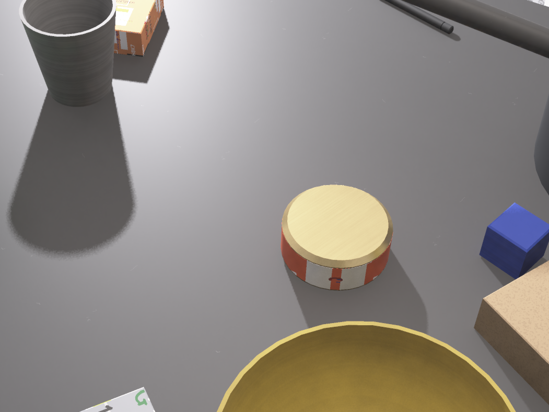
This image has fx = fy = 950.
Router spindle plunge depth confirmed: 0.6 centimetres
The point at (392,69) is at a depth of 90.4 centimetres.
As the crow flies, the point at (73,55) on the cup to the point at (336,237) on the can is 27.9 centimetres.
